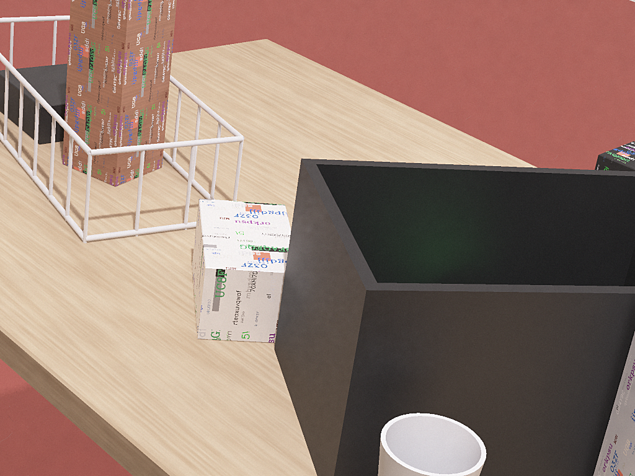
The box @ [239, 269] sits 100.1 centimetres from the camera.
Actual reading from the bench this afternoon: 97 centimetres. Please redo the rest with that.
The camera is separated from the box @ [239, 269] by 97 centimetres.
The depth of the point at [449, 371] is 79.8 centimetres.
